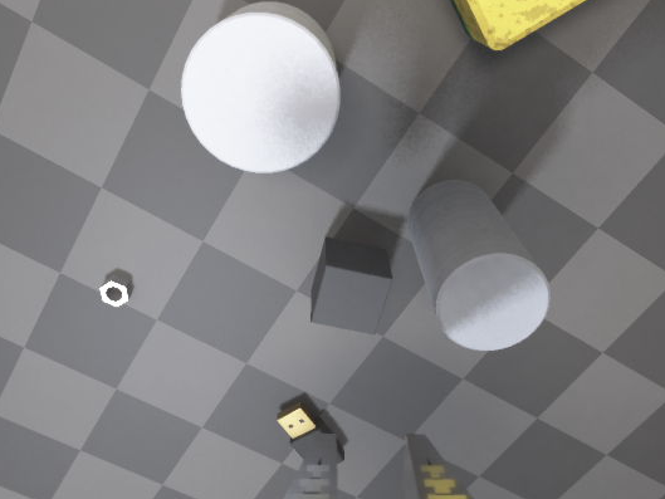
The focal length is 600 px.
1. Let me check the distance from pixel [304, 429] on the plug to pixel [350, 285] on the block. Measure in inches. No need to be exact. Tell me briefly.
Around 3 inches.
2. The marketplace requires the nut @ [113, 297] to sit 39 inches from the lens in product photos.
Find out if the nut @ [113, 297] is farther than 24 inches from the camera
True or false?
false
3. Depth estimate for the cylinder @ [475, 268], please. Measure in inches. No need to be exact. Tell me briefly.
Approximately 6 inches.
